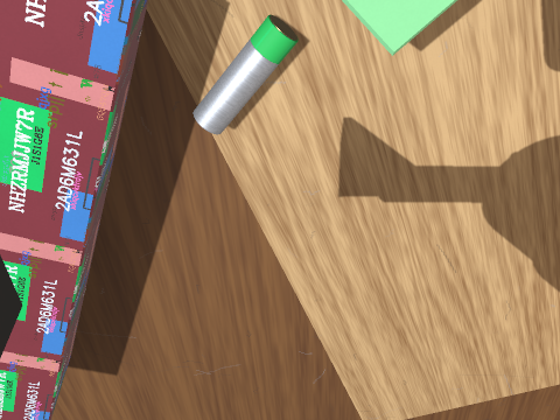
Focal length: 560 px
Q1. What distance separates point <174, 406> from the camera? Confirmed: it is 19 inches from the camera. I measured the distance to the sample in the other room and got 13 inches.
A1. 19 inches.

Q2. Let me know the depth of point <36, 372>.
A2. About 14 inches.

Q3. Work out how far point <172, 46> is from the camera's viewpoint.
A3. About 11 inches.

